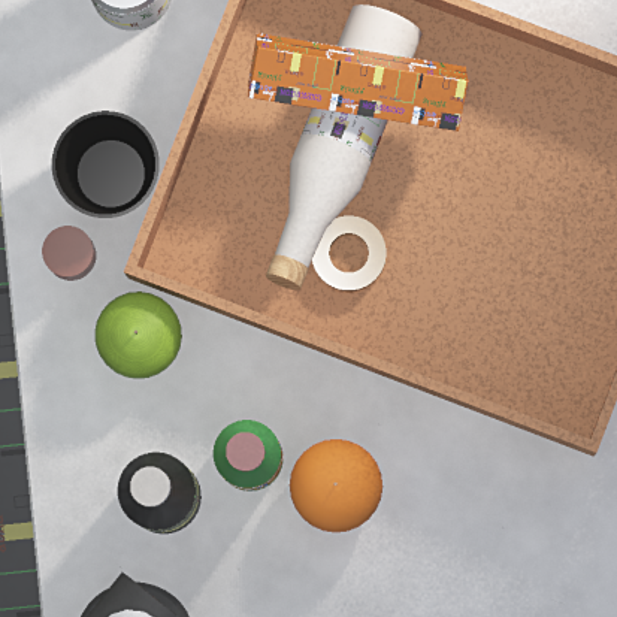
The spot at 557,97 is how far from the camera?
Around 4.49 m

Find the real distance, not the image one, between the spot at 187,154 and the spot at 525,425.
Around 0.36 m

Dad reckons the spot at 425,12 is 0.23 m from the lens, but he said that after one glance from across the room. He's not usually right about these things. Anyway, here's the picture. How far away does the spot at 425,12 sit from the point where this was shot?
Around 4.49 m

